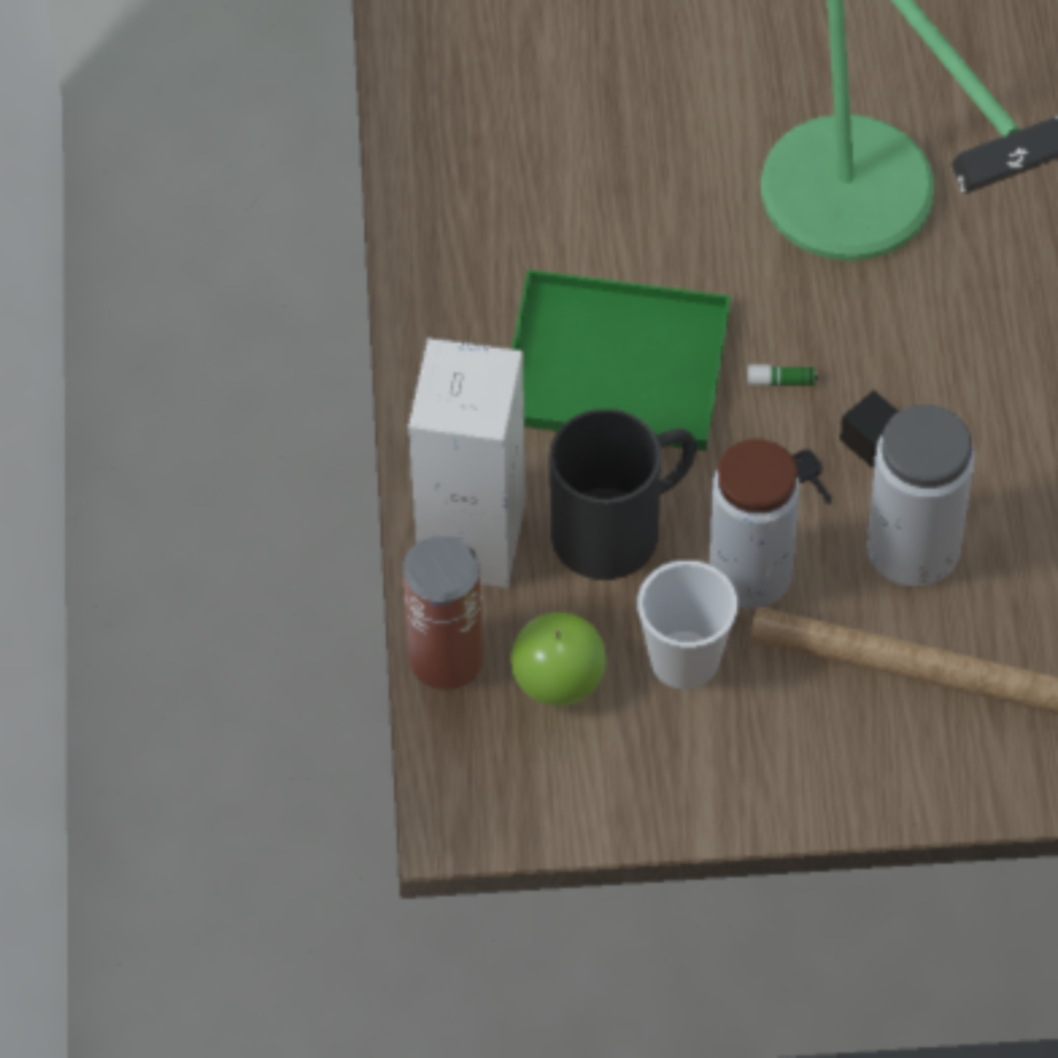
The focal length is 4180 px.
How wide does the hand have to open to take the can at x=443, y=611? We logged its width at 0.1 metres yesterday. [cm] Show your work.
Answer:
Real size ≈ 10.0 cm (from the question)
So the width is 10.0 cm.
